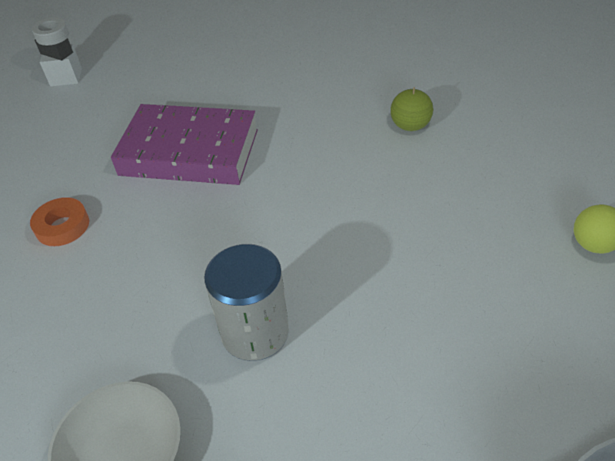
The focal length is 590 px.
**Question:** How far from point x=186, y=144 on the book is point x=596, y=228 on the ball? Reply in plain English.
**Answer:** 52.5 cm or so.

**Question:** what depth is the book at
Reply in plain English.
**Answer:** Roughly 80.5 cm.

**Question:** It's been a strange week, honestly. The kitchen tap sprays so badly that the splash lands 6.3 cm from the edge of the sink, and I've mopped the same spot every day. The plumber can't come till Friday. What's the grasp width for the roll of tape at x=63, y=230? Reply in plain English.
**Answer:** Roughly 6.6 cm.

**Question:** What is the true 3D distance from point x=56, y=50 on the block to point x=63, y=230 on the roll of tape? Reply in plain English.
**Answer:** Around 36 cm.

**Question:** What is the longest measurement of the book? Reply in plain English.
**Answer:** Roughly 18.2 cm at its longest.

